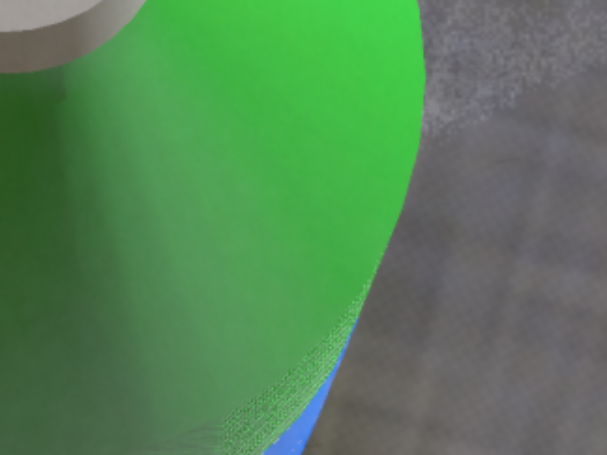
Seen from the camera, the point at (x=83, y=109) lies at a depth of 0.327 m.
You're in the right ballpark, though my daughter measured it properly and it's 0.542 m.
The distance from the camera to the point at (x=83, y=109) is 0.542 m.
